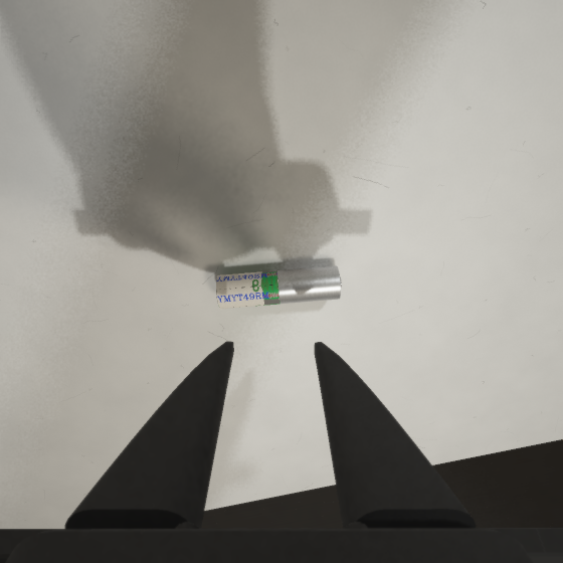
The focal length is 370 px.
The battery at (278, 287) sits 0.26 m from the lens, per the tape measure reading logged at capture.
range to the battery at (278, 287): 0.26 m.
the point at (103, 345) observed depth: 0.31 m.
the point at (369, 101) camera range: 0.22 m.
